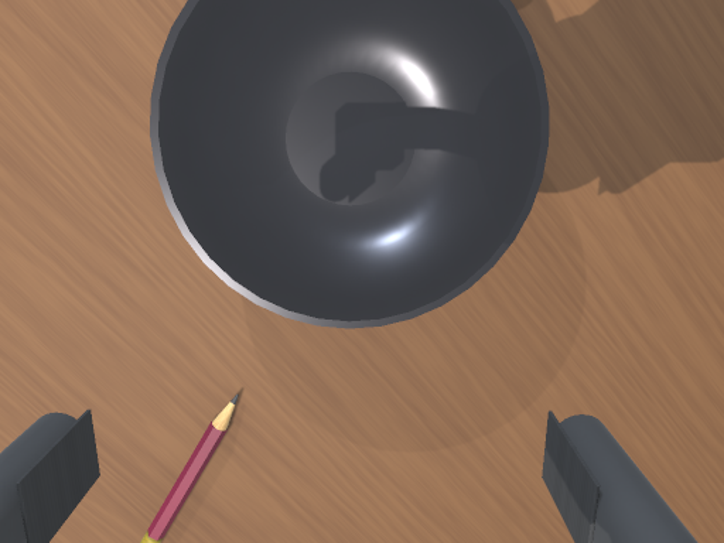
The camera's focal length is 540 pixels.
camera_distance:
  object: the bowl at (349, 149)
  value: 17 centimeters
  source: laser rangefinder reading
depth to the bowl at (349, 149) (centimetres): 17
